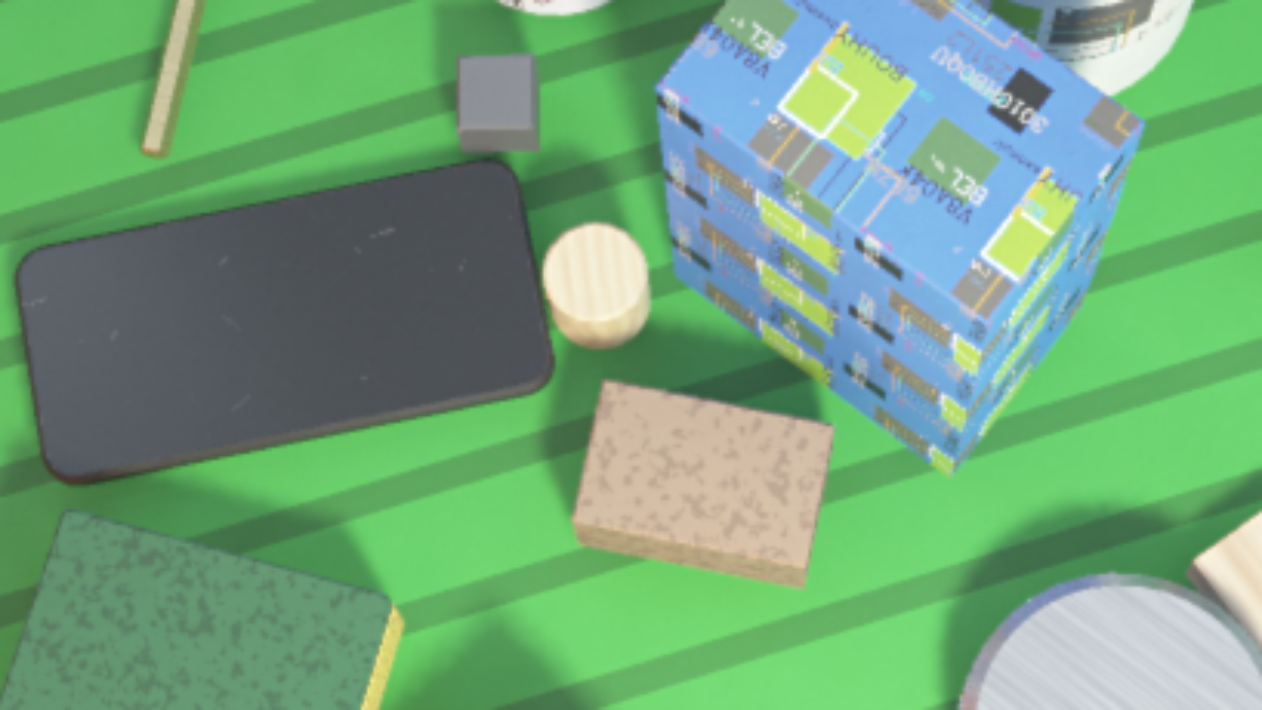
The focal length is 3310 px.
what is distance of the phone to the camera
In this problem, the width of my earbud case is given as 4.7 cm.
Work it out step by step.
True span ≈ 6.7 cm
Endpoints: (258, 205), (304, 438)
Span in the image = sqrt((304 - 258)^2 + (438 - 205)^2) = 237 px
Distance from the camera = focal length * true span / span in the image = 3310 * 6.7 / 237 = 93.6 cm
